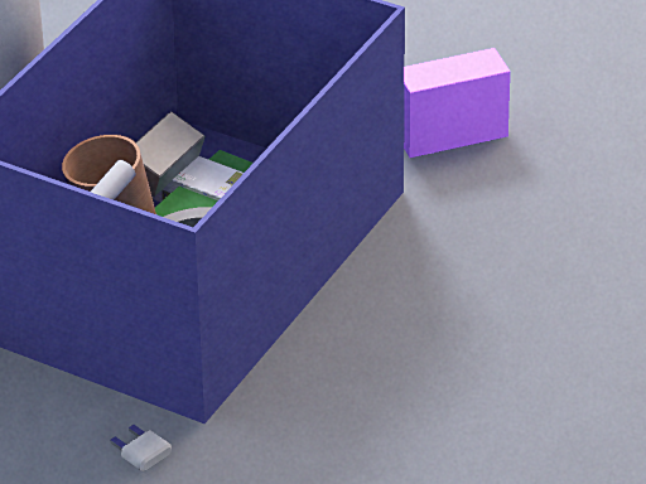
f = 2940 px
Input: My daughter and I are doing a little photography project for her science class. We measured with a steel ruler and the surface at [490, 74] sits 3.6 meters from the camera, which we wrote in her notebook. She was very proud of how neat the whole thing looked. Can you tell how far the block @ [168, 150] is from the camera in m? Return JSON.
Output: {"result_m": 3.5}
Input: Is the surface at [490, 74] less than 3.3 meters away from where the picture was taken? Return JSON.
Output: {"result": false}
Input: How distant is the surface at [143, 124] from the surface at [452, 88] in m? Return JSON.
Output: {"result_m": 0.4}
